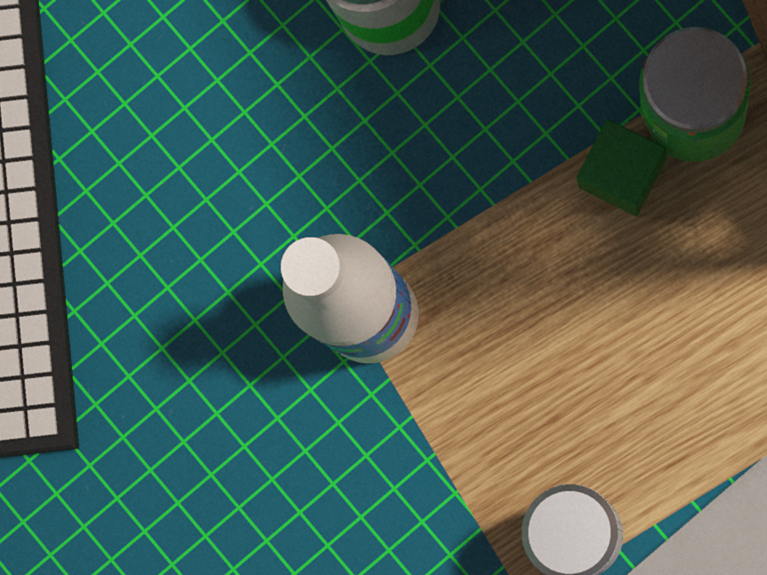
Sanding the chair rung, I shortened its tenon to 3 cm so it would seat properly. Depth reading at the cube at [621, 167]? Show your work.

Actual size ~ 4.3 cm
Edges: (589, 151), (653, 183)
Size in pixels = sqrt((653 - 589)**2 + (183 - 151)**2) = 72 px
Focal length ~ 2300 px
Depth = focal length * actual size / size in pixels = 2300 * 4.3 / 72 = 137.4 cm
